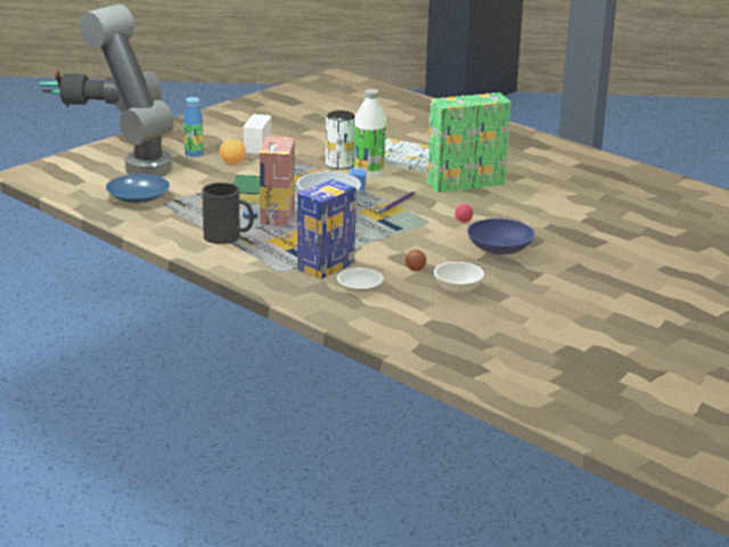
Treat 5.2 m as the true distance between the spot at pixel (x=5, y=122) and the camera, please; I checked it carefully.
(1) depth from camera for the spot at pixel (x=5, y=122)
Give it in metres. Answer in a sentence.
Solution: The spot at pixel (x=5, y=122) is at a depth of 5.2 m.
